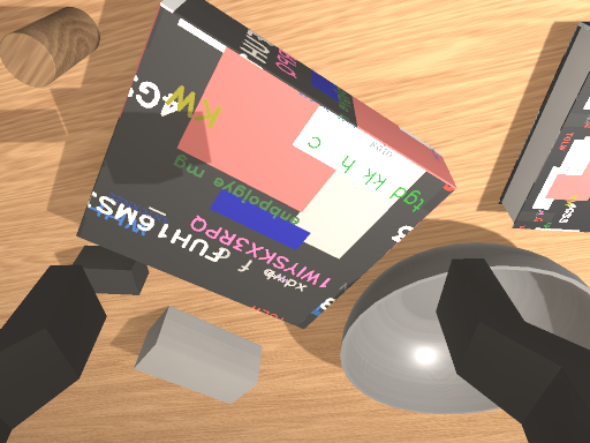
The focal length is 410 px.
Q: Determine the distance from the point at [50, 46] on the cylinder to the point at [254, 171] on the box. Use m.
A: 0.114 m
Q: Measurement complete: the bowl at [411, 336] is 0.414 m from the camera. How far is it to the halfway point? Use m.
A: 0.207 m
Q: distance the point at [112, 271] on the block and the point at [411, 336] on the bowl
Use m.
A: 0.293 m
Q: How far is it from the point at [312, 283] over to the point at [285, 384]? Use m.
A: 0.246 m
